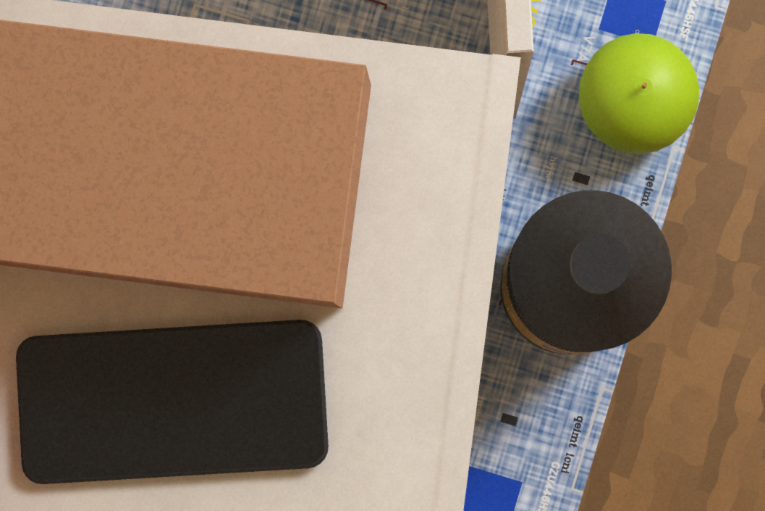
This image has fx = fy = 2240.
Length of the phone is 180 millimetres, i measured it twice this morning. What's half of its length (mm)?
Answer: 90 millimetres
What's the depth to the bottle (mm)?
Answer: Around 1316 millimetres
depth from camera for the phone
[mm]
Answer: Around 1314 millimetres
